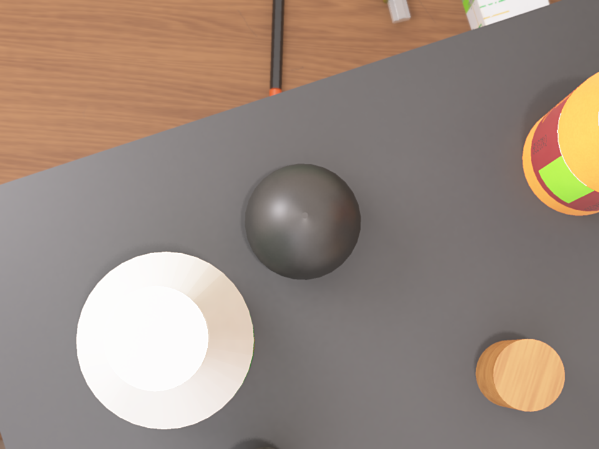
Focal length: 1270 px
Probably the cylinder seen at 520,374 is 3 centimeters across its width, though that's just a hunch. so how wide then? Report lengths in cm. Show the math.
Depth ≈ 44.8 cm
Endpoints: (520, 339), (520, 410)
Size in the image = 410 − 339 = 71 px
Physical size = depth × size in the image / focal length = 44.8 × 71 / 1270 = 2.5 cm
